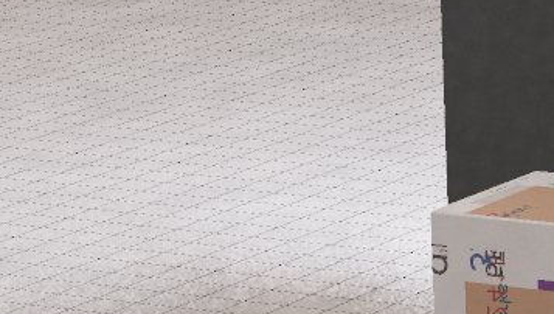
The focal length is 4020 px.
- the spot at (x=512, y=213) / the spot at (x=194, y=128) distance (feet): 3.9
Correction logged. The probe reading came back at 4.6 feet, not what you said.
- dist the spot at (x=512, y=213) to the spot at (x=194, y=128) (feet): 4.6
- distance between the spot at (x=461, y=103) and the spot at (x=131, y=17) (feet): 5
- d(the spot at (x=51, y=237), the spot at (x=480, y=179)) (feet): 2.4
